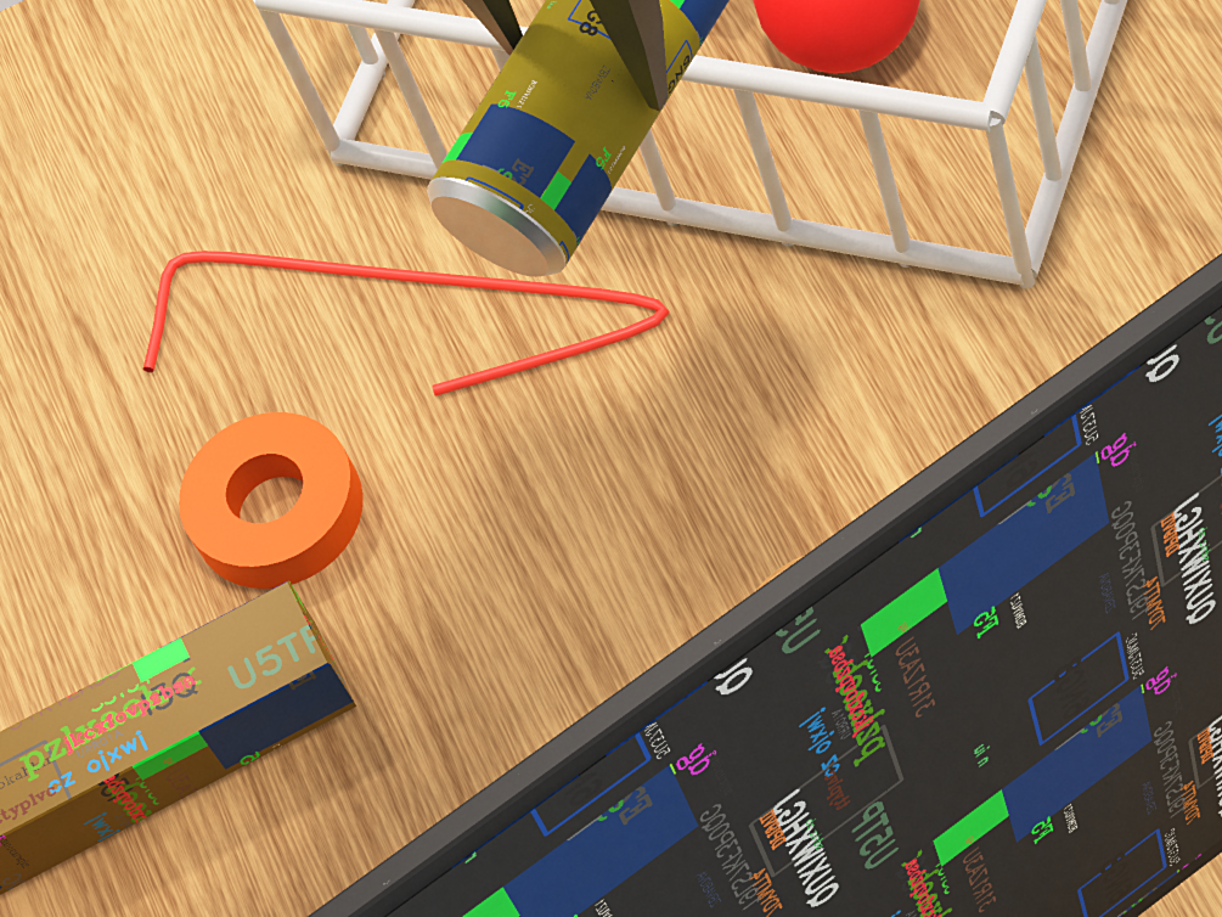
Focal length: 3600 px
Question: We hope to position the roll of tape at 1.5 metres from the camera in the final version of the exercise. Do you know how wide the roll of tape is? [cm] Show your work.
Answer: Depth: about 143.6 cm
Opposite edges: (196, 545), (347, 454)
Size in pixels = sqrt((347 - 196)^2 + (545 - 454)^2) = 176 px
Real size = depth * size in pixels / focal length = 143.6 * 176 / 3600 = 7.0 cm
